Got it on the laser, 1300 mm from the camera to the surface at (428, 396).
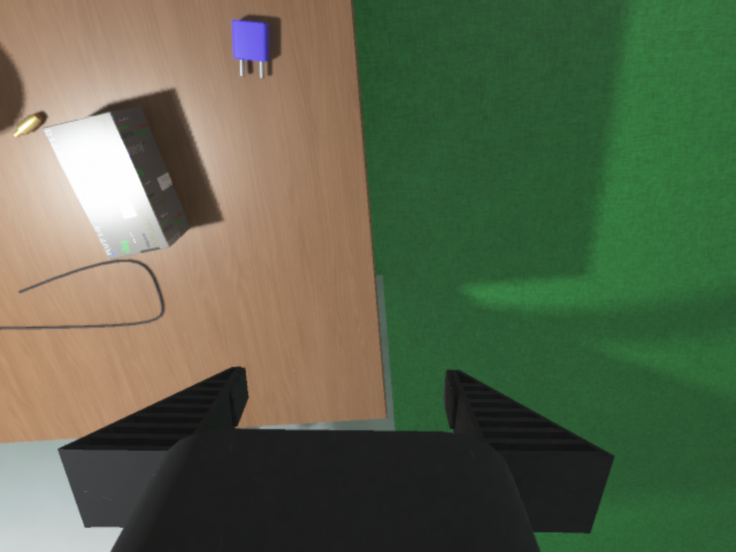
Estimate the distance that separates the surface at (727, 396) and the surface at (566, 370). Straight line: 508 mm.
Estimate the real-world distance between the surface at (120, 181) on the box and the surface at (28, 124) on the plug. I get 102 mm.
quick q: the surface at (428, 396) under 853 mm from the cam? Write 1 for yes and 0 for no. 0
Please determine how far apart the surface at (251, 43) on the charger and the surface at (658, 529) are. Straight line: 1995 mm.
